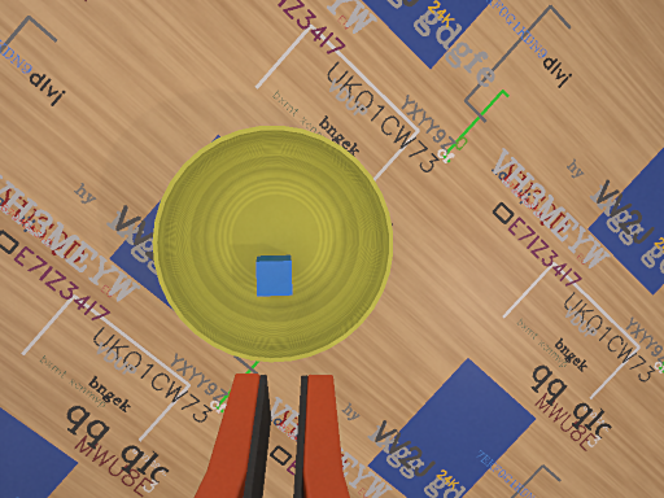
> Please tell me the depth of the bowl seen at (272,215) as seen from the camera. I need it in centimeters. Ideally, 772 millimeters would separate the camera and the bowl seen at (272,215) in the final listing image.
40.8 cm
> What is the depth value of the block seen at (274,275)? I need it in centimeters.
38.7 cm
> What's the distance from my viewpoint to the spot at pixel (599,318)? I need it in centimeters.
45.4 cm
